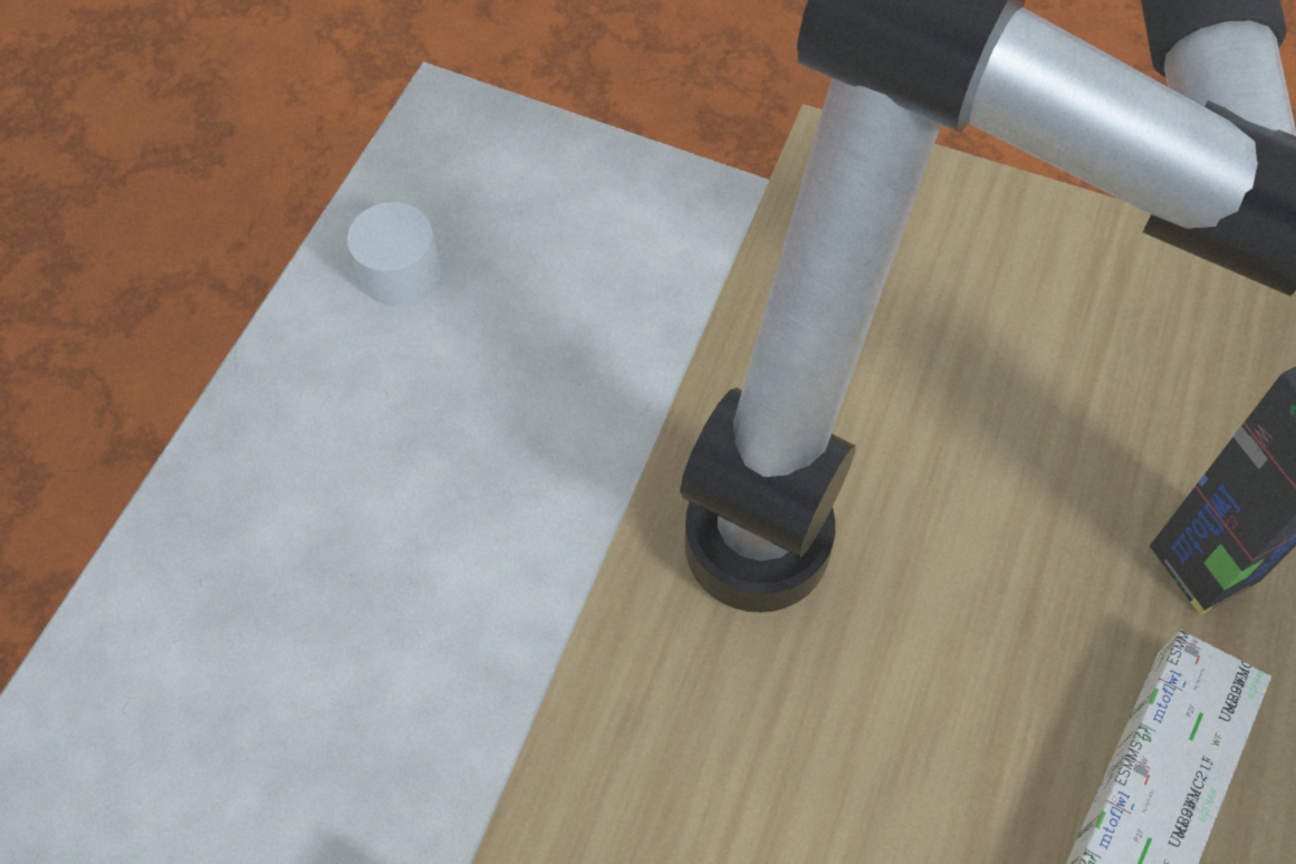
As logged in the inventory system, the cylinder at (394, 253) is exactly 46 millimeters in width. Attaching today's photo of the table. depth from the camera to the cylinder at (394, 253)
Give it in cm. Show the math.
Physical size ≈ 4.6 cm (from the question)
Edges: (354, 264), (434, 244)
Apparent size = √((434 - 354)² + (264 - 244)²) = 82 px
Focal length ≈ 1420 px
Depth = focal length × physical size / apparent size = 1420 × 4.6 / 82 = 79.7 cm
